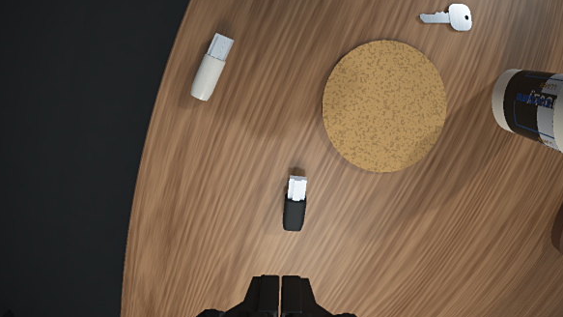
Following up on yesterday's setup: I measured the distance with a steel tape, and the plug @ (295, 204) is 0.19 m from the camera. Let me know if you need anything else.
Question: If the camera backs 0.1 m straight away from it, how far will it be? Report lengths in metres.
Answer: 0.29 m

